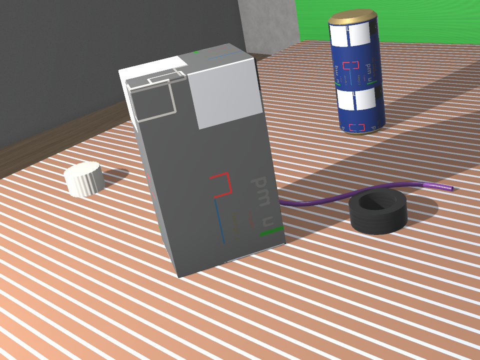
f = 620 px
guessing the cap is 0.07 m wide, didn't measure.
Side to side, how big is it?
0.04 m
